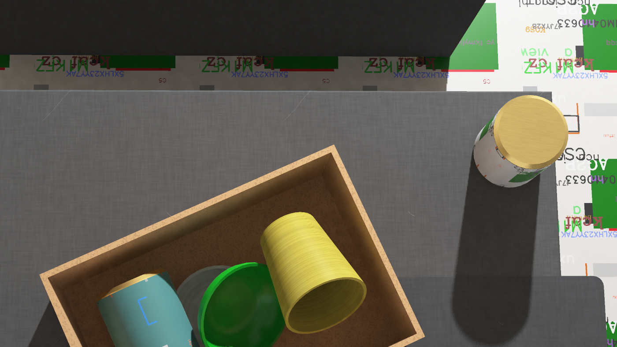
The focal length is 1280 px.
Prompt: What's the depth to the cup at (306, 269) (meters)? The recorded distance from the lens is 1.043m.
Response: 1.043

